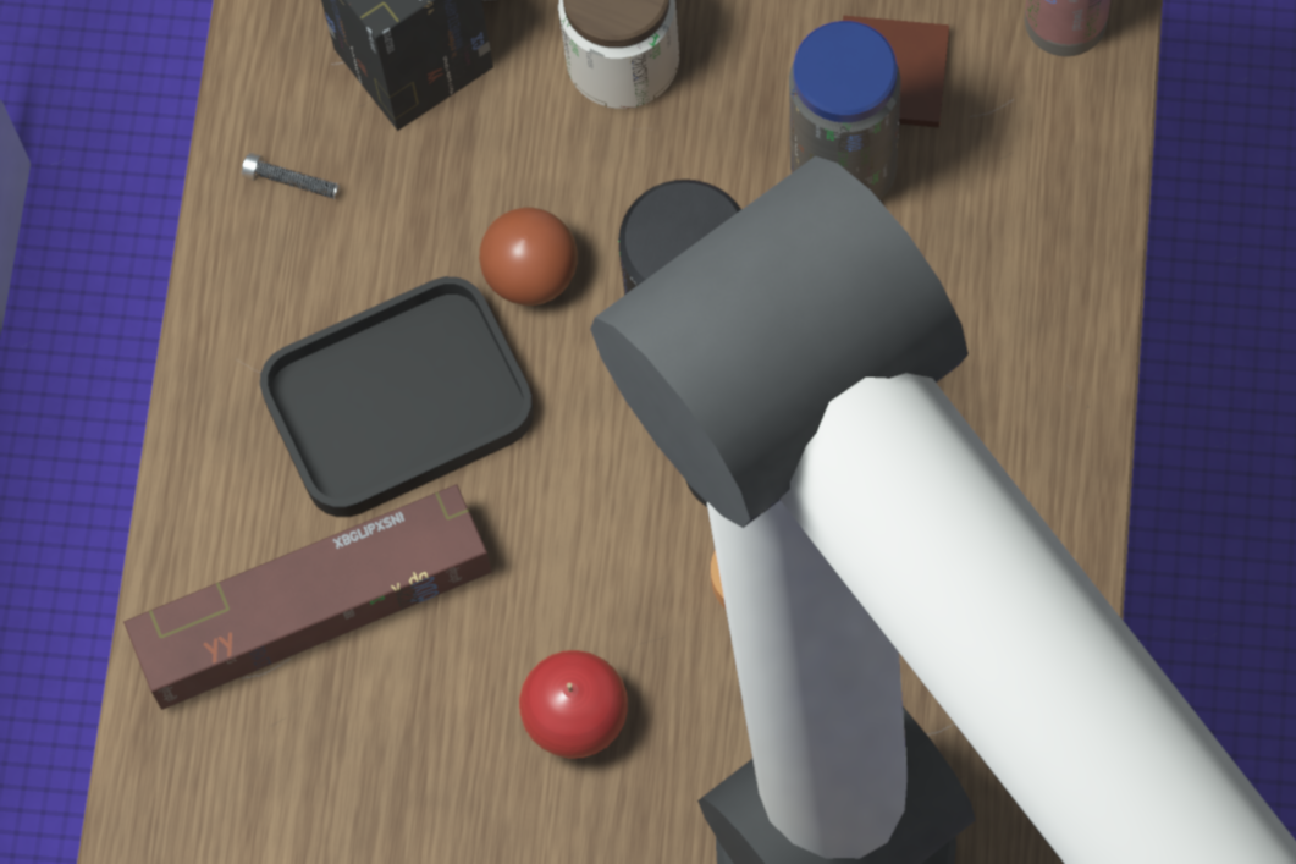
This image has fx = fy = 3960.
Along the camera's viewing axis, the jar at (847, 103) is 2.2 m out.
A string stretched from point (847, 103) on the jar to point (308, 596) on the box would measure 0.41 m.
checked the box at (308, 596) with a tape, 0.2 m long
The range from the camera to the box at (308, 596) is 2.21 m.
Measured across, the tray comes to 0.14 m.
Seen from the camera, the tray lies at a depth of 2.29 m.
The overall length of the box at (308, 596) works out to 0.2 m.
